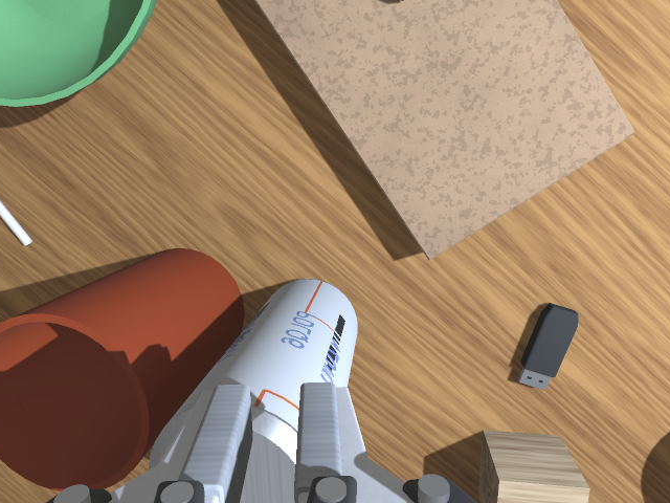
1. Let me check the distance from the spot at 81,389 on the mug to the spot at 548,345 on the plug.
~230 mm
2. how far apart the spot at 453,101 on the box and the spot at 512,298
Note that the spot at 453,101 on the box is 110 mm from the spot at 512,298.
110 mm
